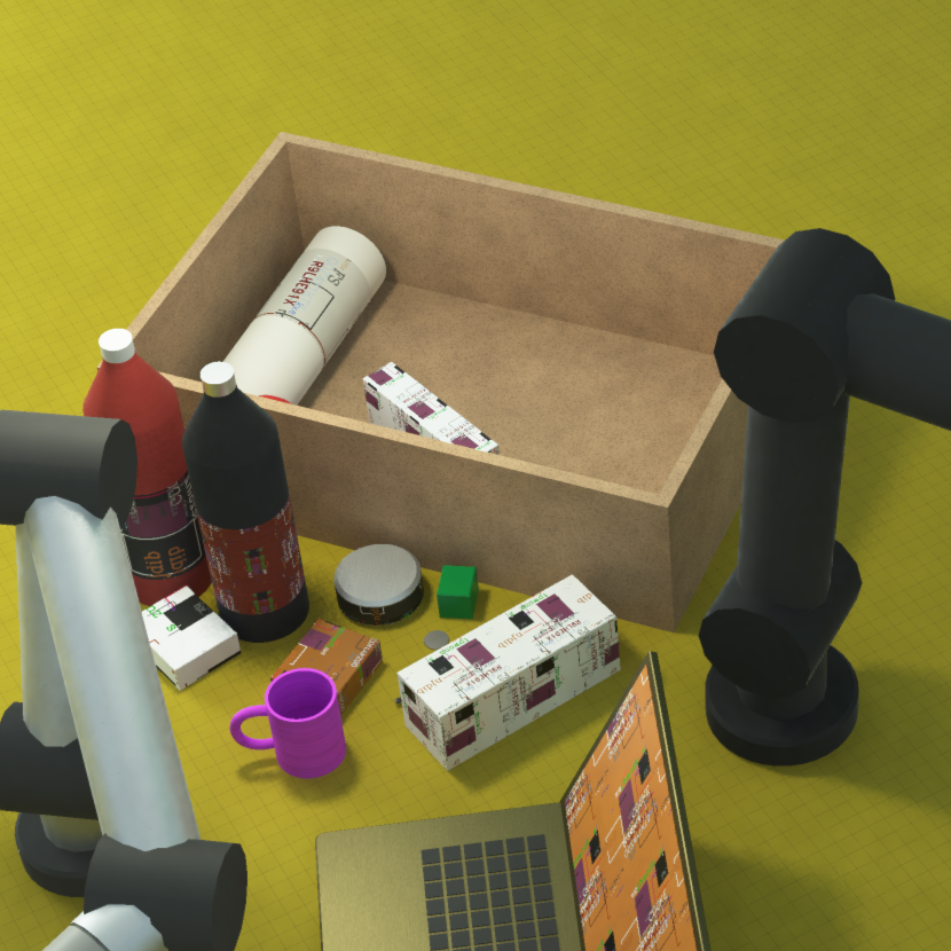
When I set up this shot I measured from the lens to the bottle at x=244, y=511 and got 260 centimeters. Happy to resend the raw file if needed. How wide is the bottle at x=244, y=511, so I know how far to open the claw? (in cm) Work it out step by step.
Depth ≈ 260.0 cm (given)
Edges: (196, 511), (287, 492)
Span in pixels = √((287 − 196)² + (511 − 492)²) = 93 px
Focal length ≈ 2780 px
Real span = depth × span in pixels / focal length = 260.0 × 93 / 2780 = 8.7 cm
